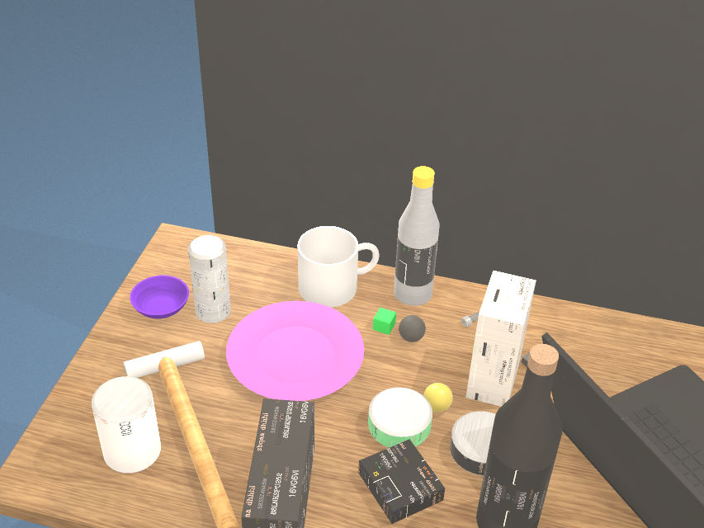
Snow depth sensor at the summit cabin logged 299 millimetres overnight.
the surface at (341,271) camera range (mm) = 1445
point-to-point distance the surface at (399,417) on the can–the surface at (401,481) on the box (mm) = 97
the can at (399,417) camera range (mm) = 1285
